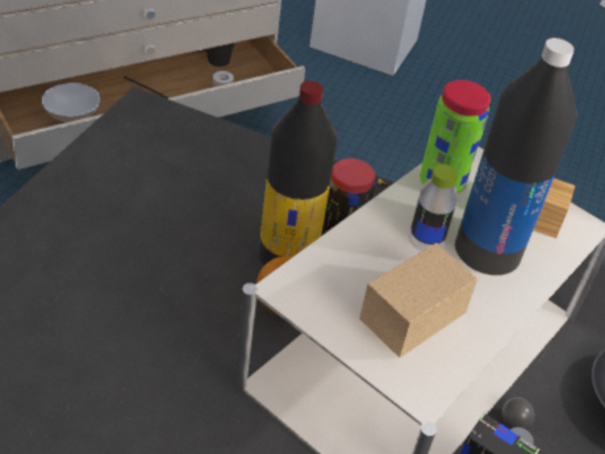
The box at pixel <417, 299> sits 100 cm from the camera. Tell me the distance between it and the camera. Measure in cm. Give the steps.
Depth = 100.0 cm, as given
There's nothing to calculate: the depth is 100.0 cm.
